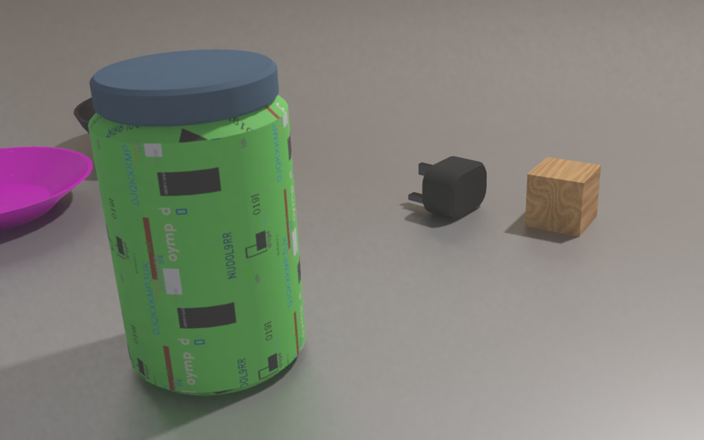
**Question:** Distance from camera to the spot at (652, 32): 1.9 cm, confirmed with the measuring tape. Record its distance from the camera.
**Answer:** 1.9 cm can't be right. It looks like about 108.2 cm.

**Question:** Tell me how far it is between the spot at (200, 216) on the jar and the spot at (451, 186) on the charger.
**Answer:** 23.4 cm

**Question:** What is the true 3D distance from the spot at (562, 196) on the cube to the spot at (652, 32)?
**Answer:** 67.8 cm

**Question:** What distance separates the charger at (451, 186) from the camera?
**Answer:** 52.6 cm

